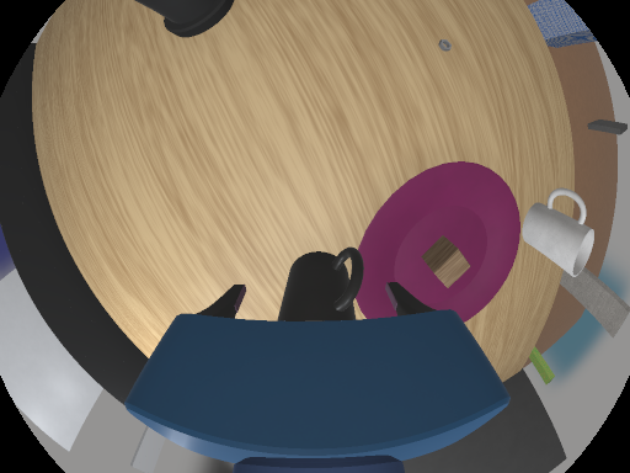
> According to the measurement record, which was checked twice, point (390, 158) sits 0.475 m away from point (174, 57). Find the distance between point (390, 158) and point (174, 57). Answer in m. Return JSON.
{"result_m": 0.475}
